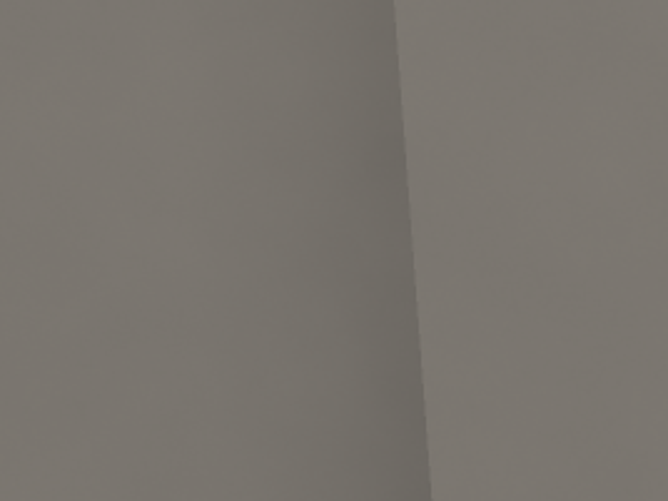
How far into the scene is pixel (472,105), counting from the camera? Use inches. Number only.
24.2
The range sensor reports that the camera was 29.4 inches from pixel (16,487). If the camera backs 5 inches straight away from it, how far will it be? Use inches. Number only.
34.4
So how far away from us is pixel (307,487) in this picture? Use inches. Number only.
29
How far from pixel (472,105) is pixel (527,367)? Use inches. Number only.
2
